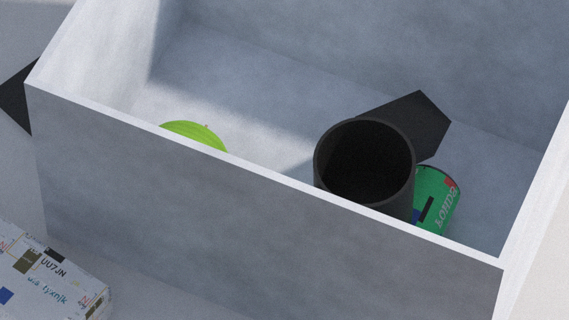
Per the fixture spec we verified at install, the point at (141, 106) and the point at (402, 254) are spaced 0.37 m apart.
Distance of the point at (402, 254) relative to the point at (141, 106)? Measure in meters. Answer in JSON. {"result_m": 0.37}
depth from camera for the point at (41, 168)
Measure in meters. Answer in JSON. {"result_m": 1.45}
